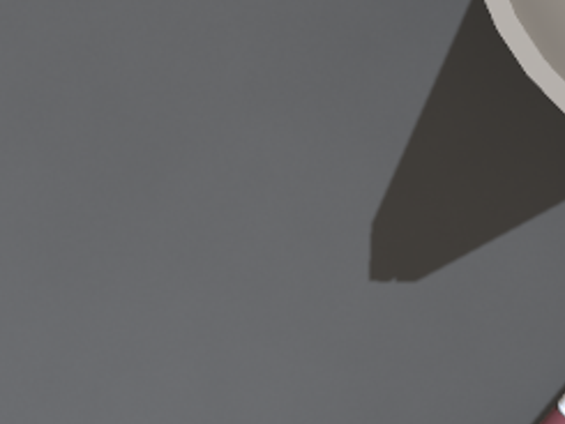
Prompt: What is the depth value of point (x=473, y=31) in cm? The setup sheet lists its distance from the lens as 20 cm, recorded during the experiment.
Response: 20 cm

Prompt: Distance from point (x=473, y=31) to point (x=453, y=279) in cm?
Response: Approximately 5.6 cm

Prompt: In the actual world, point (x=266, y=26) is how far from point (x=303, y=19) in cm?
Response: Approximately 0.8 cm

